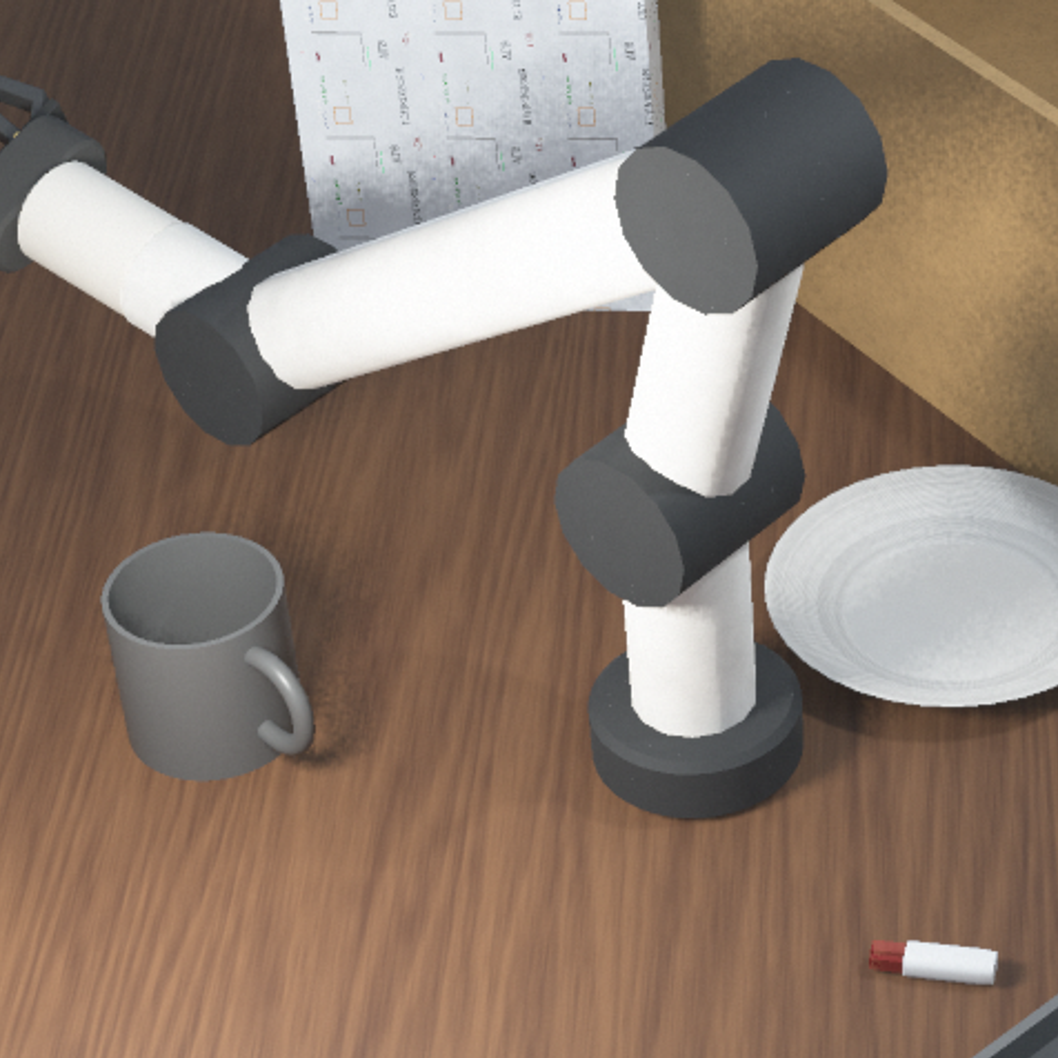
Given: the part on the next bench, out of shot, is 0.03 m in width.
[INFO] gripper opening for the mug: 0.08 m
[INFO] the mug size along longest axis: 0.12 m
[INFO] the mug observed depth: 1.64 m
